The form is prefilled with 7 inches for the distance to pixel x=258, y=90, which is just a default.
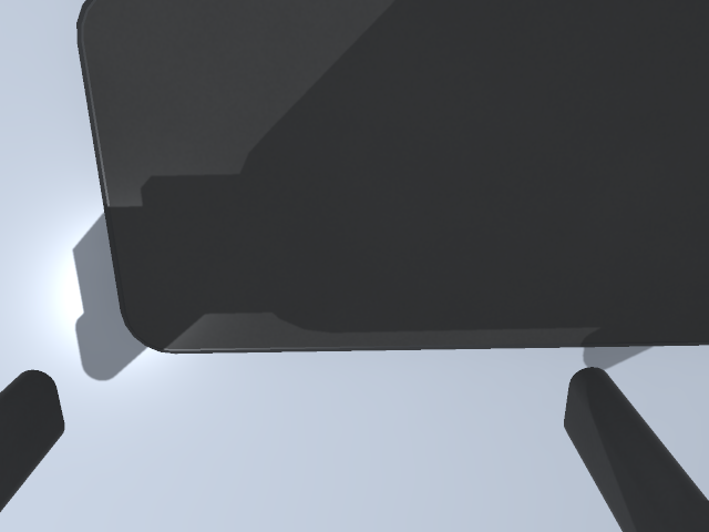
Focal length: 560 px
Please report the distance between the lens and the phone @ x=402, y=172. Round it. 4 inches
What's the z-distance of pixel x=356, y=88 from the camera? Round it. 4 inches
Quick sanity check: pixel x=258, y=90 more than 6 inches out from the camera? no
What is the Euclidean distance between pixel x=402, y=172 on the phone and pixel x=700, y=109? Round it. 2 inches
